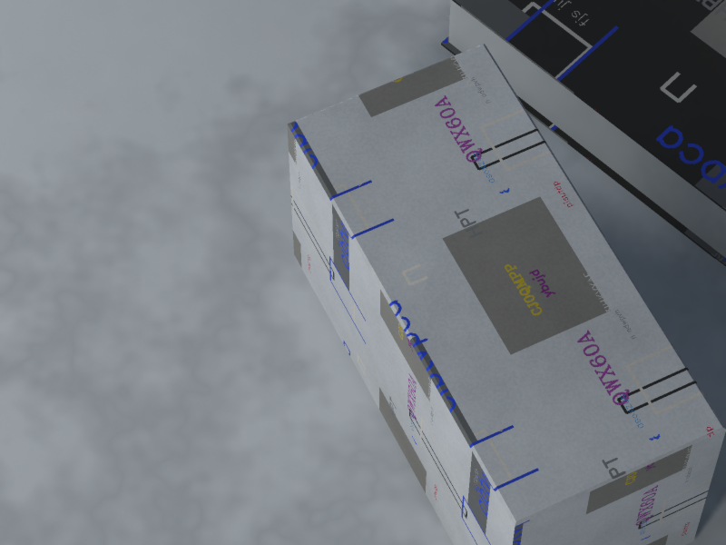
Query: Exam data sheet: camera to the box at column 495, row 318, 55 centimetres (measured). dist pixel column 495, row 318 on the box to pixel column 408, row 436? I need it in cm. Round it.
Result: About 5 centimetres.
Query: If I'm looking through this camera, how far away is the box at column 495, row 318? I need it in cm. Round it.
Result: 55 centimetres.
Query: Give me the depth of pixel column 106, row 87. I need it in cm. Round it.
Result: About 66 centimetres.
